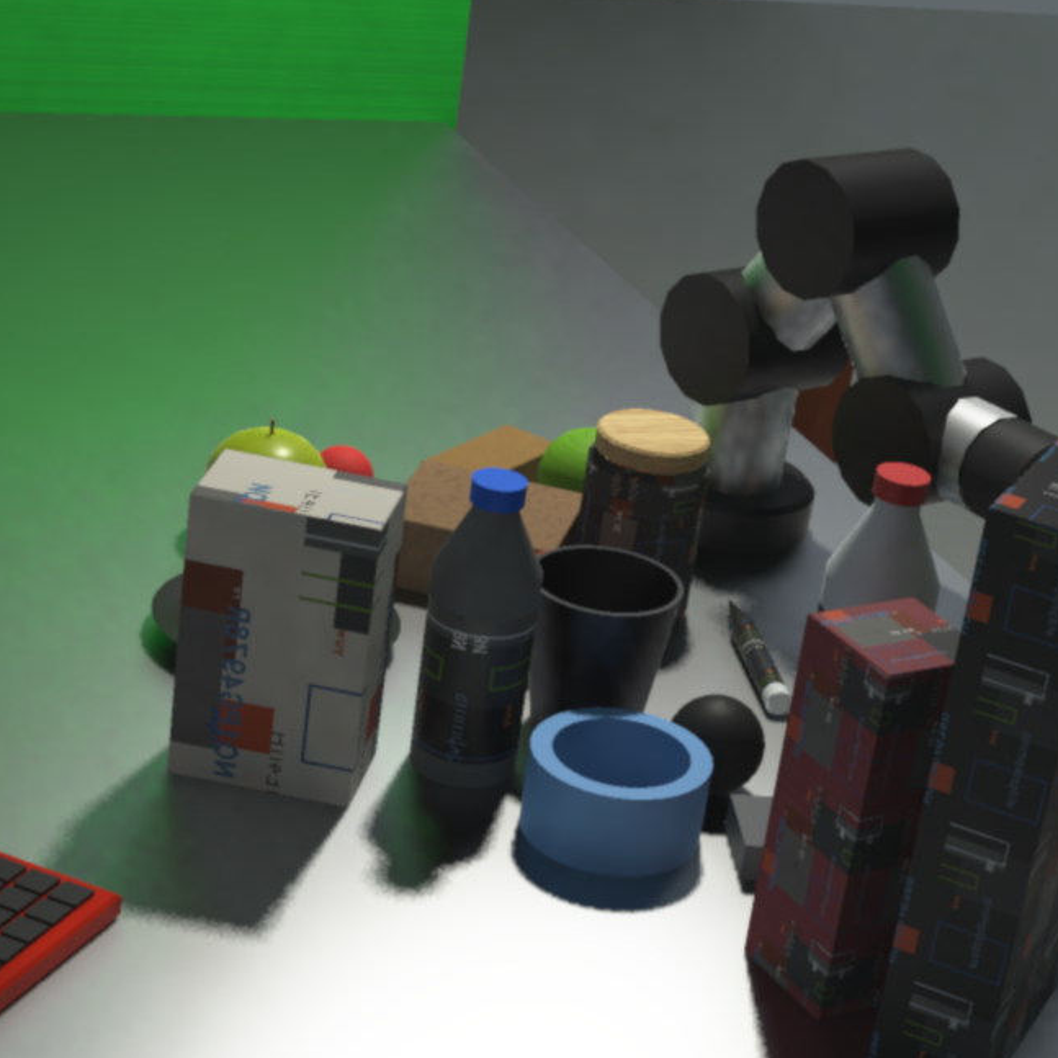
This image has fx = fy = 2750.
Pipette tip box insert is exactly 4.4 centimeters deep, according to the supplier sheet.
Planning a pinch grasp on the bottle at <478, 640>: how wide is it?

~6 centimeters

